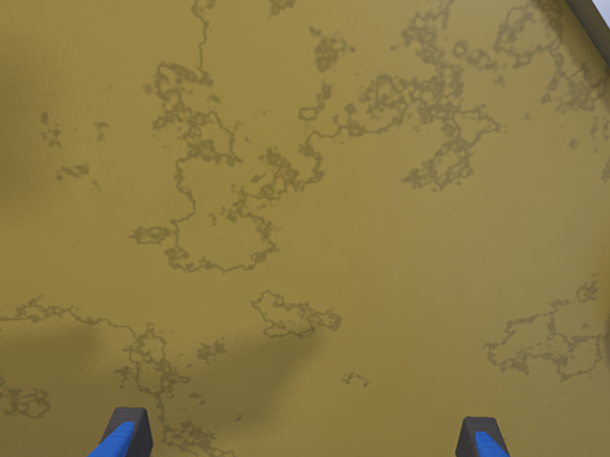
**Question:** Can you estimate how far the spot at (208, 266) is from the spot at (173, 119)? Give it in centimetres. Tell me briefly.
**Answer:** Roughly 5.2 cm in a straight line.

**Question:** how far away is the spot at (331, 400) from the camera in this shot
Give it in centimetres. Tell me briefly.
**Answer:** I'd say 20.3 cm.

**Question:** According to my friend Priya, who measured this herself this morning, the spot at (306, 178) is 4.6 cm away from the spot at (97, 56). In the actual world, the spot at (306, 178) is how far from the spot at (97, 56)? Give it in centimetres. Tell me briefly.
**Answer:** 4.6 cm, going by the figure you gave.

